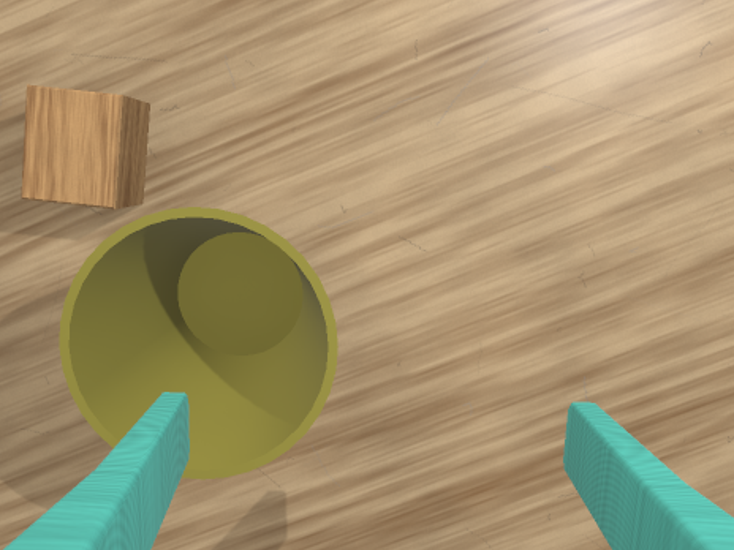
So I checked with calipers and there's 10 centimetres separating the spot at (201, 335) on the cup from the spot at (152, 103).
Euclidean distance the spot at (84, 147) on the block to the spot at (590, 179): 20.2 centimetres.
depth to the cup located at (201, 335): 28.6 centimetres.
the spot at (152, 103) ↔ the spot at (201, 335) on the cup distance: 10 centimetres.
